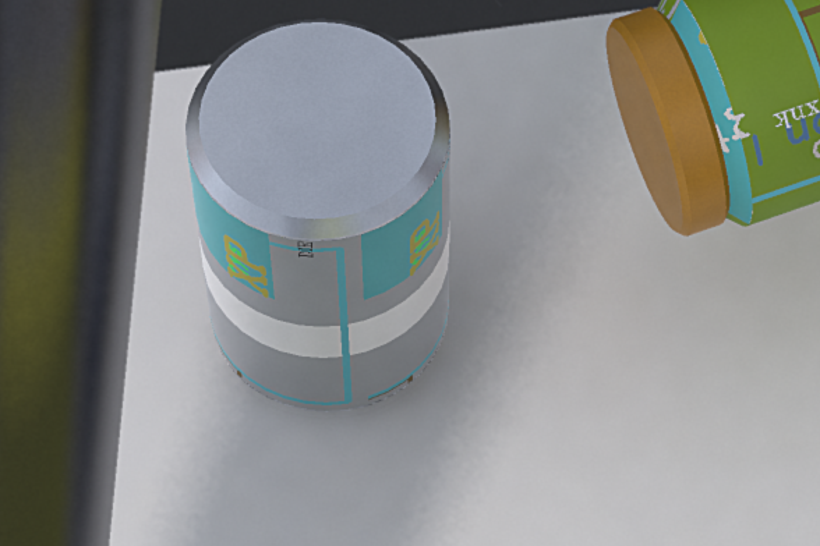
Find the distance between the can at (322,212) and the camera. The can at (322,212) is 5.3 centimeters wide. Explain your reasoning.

Actual size ≈ 5.3 cm (from the question)
Edges: (197, 215), (448, 215)
Size in the image = 448 − 197 = 251 px
Focal length ≈ 2850 px
Depth = focal length × actual size ÷ size in the image = 2850 × 5.3 ÷ 251 = 60.2 cm
